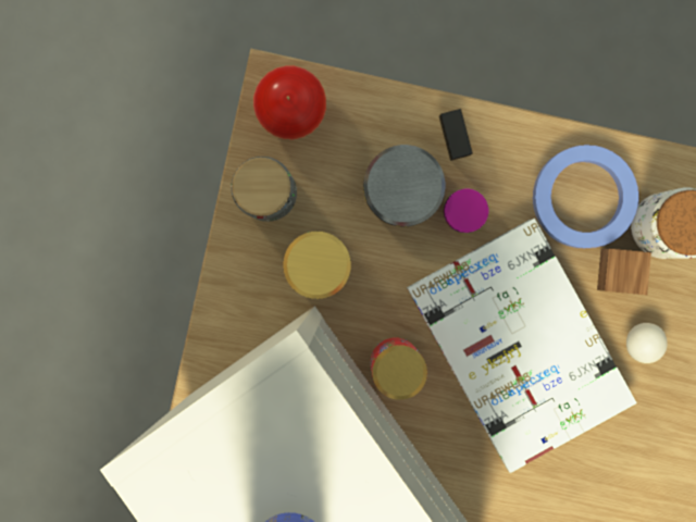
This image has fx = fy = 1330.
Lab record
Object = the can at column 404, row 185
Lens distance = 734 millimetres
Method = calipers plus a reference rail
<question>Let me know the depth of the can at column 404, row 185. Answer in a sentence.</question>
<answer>Relative to the camera, the can at column 404, row 185 sits at a depth of 734 millimetres.</answer>
